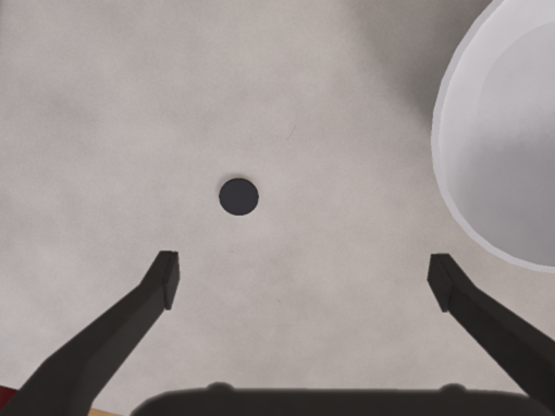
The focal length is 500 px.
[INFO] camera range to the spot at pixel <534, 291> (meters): 0.26
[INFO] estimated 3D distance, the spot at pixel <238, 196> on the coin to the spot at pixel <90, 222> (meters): 0.074
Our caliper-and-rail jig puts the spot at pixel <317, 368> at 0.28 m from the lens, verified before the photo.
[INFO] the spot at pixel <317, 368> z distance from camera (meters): 0.28
